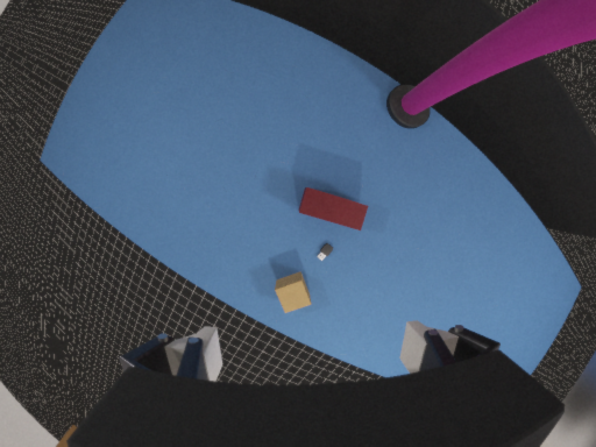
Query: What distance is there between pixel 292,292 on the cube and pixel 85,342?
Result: 1779 mm
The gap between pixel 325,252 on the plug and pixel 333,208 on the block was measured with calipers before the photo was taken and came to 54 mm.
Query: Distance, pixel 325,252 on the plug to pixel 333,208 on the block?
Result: 54 mm
